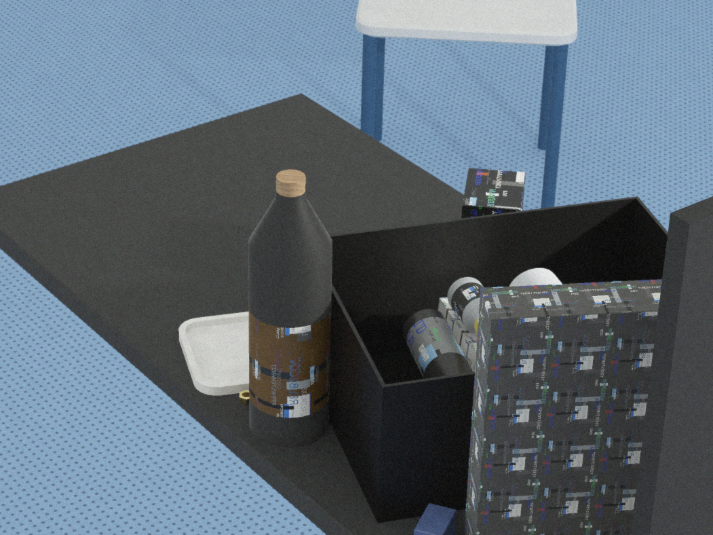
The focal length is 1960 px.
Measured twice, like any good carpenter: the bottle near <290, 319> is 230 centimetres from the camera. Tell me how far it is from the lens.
230 centimetres

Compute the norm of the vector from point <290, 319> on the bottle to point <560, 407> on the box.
36 centimetres

